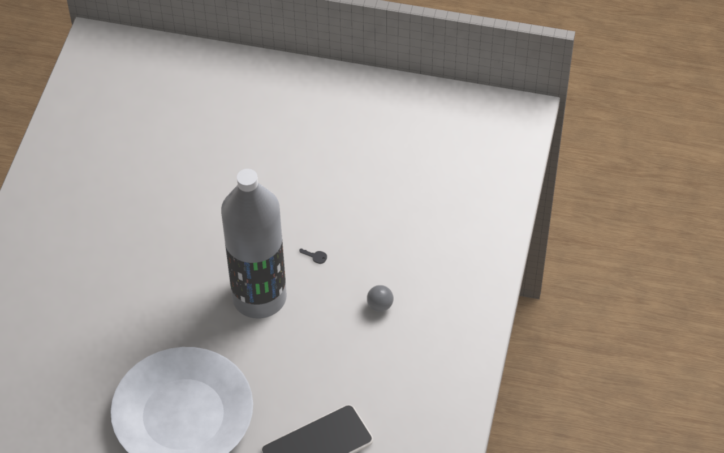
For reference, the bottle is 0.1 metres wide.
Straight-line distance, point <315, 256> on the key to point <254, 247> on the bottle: 0.3 metres.
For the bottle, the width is 0.1 metres.
